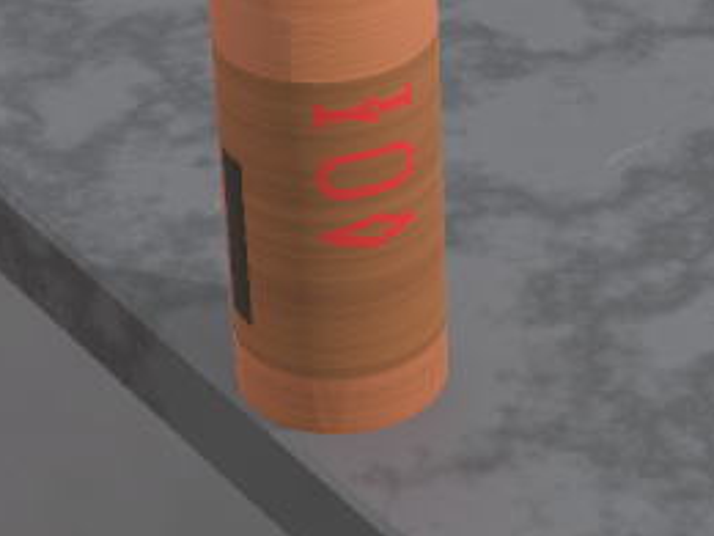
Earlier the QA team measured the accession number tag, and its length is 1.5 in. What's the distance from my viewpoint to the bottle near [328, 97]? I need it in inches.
26 in
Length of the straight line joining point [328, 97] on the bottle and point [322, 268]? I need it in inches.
1.6 in
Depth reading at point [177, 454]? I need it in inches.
72 in
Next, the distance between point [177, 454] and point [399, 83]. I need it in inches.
46.4 in
